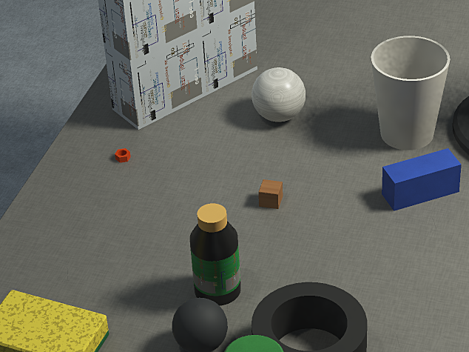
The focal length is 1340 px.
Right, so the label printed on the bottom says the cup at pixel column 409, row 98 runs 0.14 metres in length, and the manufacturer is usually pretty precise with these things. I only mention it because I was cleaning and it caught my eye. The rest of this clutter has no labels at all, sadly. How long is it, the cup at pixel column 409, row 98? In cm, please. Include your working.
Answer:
Physical size ~ 14.0 cm (your figure)
There's nothing to calculate: the length is 14.0 cm.
